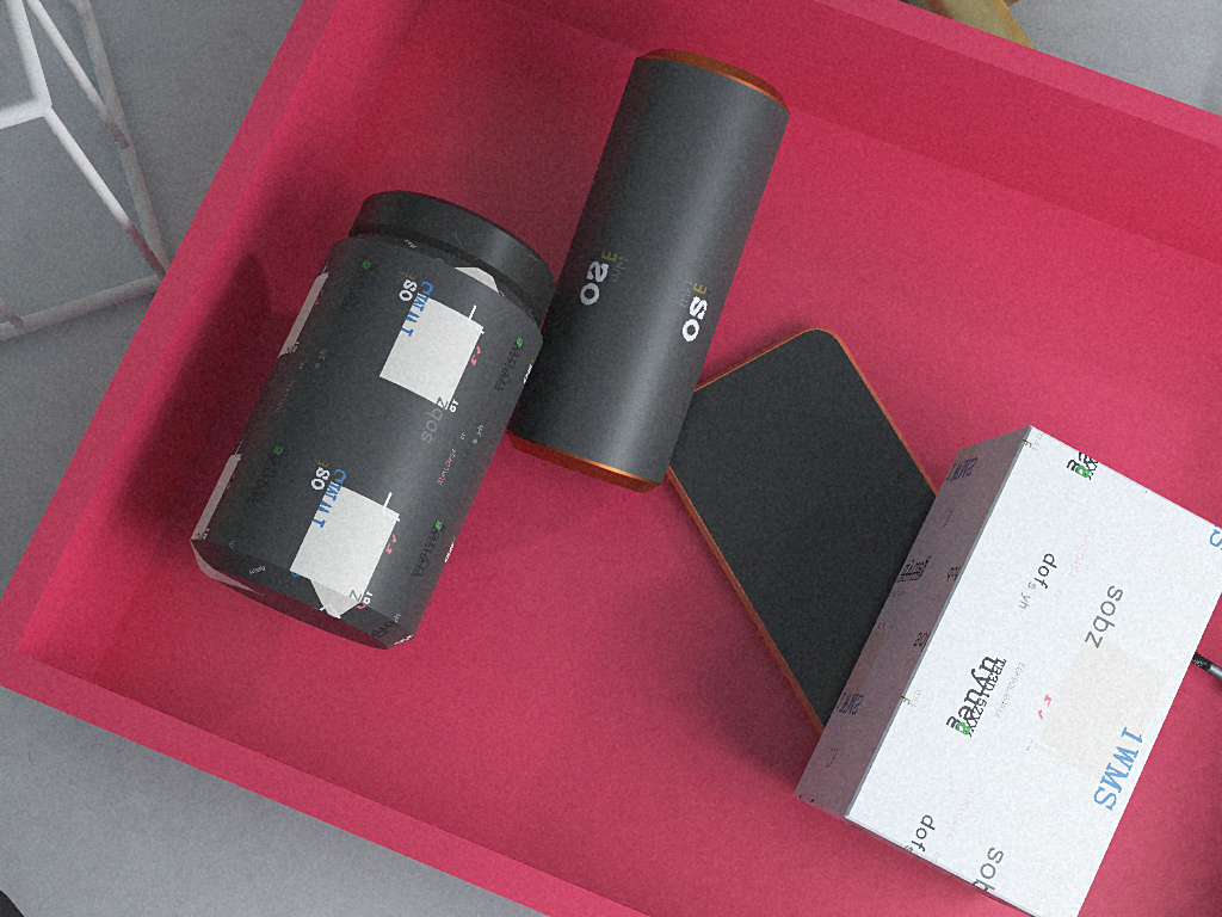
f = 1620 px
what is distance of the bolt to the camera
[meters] 0.527
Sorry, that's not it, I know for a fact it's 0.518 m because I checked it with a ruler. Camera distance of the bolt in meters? 0.518
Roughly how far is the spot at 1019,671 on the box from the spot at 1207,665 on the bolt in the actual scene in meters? 0.104
